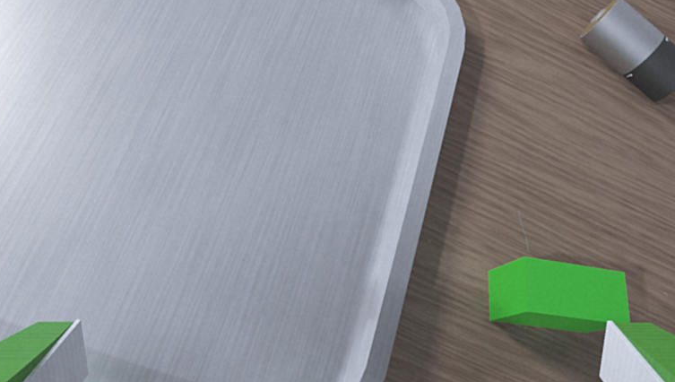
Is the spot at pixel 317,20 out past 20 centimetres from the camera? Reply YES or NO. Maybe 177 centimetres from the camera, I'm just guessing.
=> YES
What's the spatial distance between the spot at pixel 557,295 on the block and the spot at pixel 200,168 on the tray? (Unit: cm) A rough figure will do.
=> ~14 centimetres
